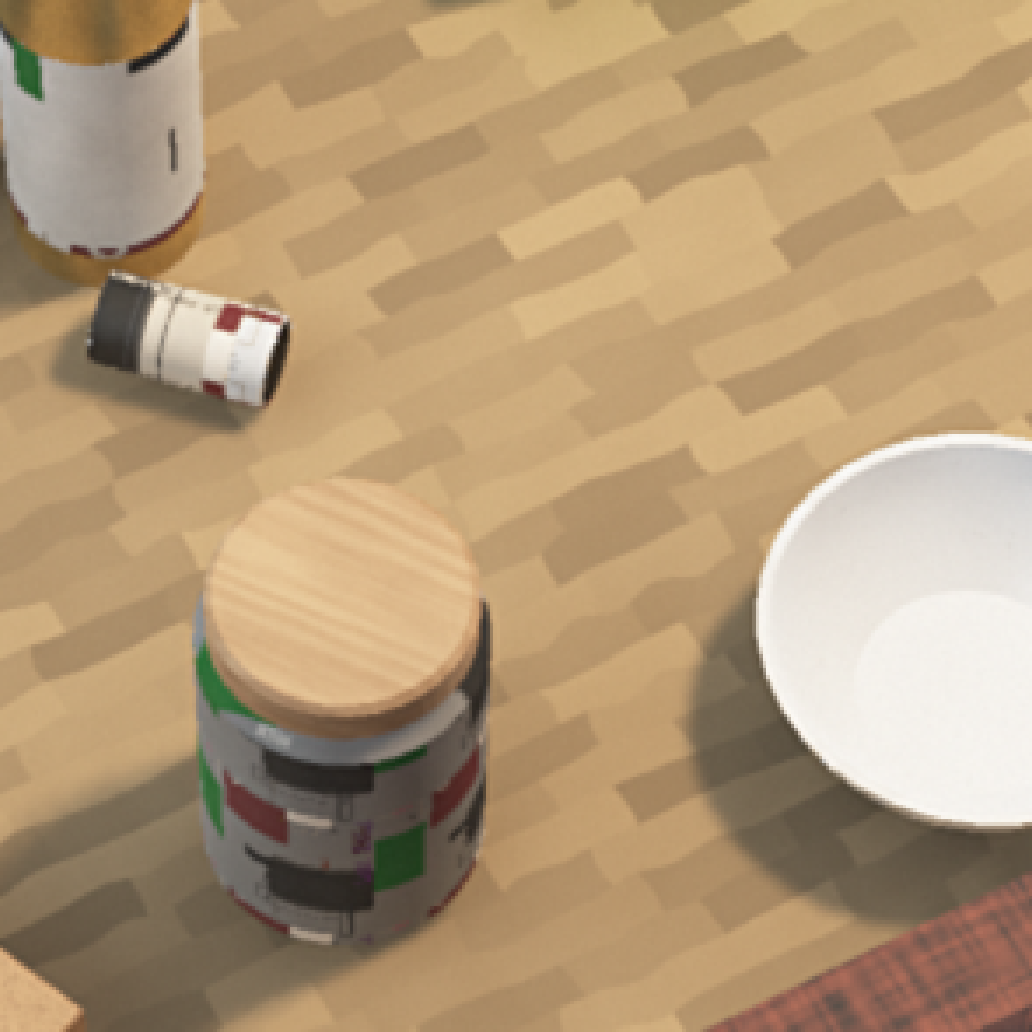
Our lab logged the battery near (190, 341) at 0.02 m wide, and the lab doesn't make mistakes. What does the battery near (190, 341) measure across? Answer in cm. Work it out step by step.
Real span ≈ 2.0 cm, as given
There's nothing to calculate: the width is 2.0 cm.
